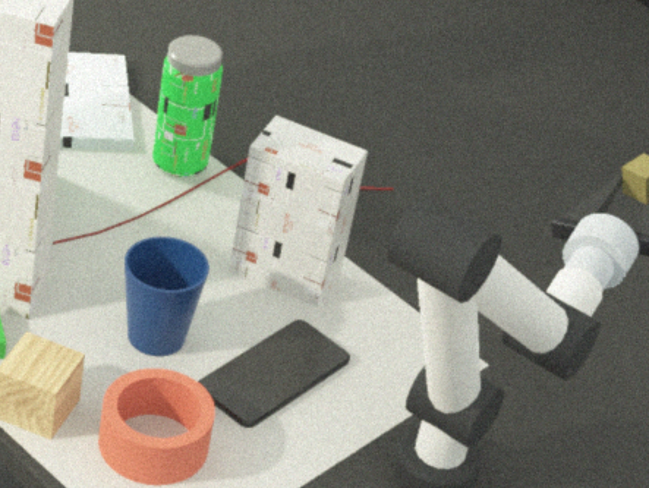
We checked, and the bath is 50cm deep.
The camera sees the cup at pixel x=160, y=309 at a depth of 177cm.
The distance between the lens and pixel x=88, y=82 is 212cm.
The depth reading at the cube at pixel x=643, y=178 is 186cm.
